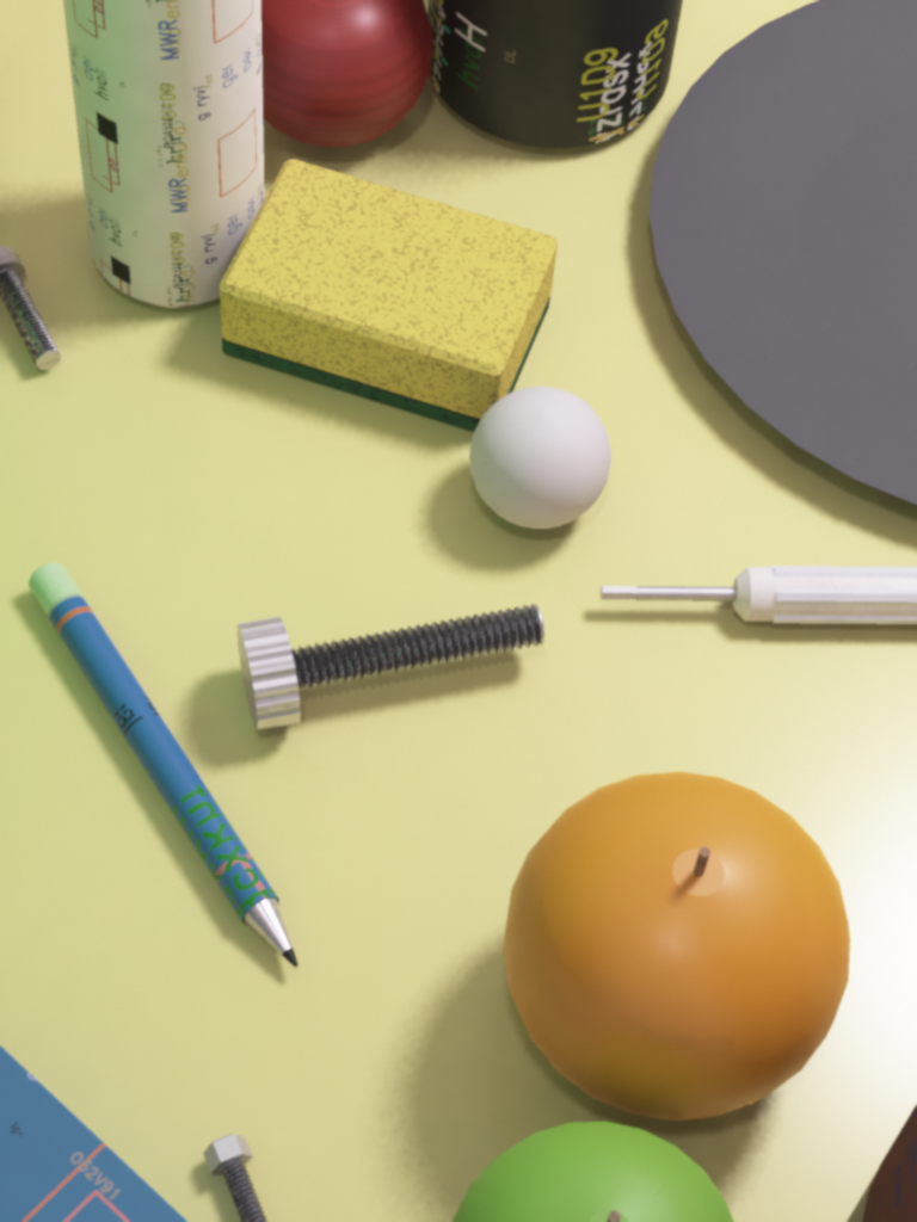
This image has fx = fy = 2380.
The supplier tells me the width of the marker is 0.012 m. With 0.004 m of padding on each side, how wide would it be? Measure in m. 0.02 m
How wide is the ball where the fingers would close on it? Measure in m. ~0.043 m
